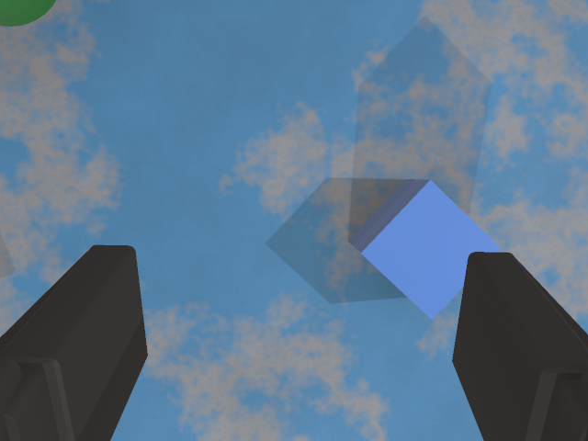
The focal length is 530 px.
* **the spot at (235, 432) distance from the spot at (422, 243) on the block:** 5 inches
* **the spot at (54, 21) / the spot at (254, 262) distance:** 6 inches
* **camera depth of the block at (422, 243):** 8 inches
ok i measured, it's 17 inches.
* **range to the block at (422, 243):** 17 inches
